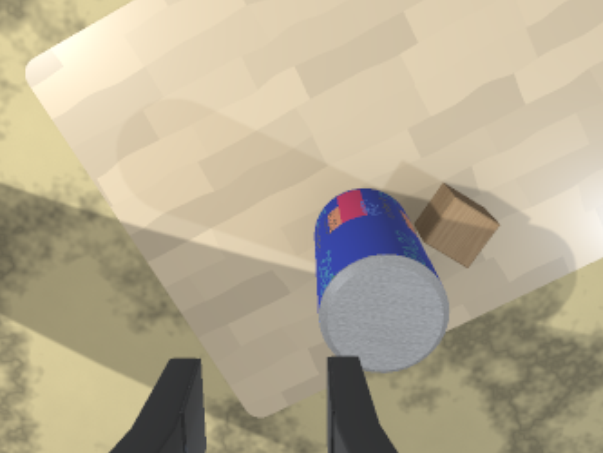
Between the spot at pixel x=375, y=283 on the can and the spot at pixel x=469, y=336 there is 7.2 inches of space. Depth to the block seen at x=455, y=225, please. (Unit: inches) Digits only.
14.7
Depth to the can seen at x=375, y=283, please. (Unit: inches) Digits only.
11.5
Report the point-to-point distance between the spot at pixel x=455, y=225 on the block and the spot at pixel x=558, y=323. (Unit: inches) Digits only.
5.3
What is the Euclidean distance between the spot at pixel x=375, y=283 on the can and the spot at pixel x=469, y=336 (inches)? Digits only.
7.2
